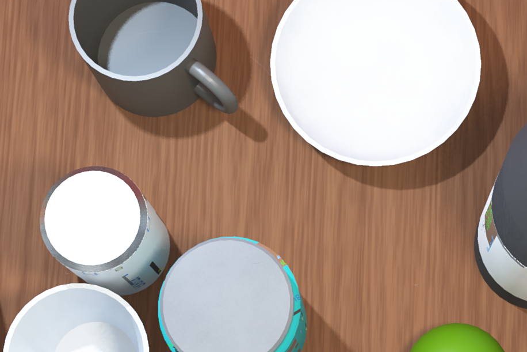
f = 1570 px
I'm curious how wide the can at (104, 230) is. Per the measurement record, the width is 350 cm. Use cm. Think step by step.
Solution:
350 cm can't be right, so I'll go by the picture.
Distance from the camera ≈ 95.9 cm
Edges: (62, 264), (146, 200)
Size in the image = √((146 - 62)² + (264 - 200)²) = 106 px
Actual size = distance from the camera × size in the image / focal length = 95.9 × 106 / 1570 = 6.5 cm
